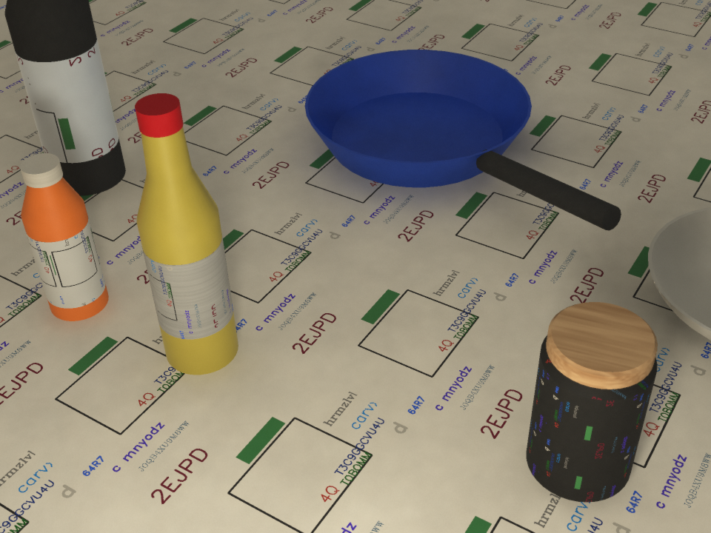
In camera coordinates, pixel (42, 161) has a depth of 73.4 cm.
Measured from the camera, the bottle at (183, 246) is 66.8 cm away.
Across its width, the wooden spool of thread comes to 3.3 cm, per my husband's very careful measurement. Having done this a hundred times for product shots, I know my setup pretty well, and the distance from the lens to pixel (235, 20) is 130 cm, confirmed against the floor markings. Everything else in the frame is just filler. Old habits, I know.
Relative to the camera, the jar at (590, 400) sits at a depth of 59.5 cm.
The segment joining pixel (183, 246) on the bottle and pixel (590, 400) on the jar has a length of 31 cm.
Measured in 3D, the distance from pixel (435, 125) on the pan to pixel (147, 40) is 44.5 cm.
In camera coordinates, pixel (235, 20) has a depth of 130 cm.
